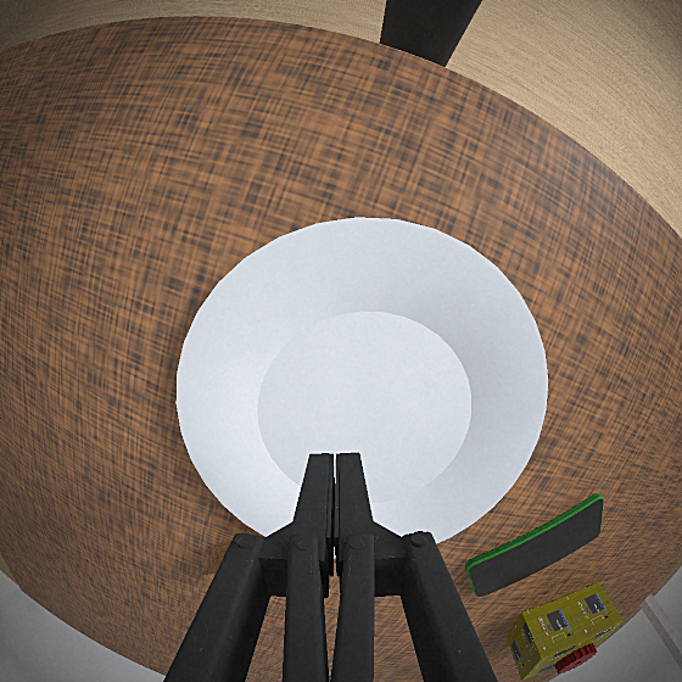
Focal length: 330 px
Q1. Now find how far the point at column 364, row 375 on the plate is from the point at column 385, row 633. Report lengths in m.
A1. About 0.309m.

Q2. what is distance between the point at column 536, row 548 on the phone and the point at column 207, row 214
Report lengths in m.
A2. About 0.357m.

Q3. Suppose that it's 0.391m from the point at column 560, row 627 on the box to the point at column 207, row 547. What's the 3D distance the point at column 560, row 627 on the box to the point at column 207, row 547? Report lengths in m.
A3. 0.391m.

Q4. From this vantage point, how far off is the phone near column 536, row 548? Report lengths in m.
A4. About 0.216m.

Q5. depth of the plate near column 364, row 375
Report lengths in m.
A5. About 0.184m.

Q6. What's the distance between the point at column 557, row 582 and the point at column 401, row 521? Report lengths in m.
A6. About 0.252m.

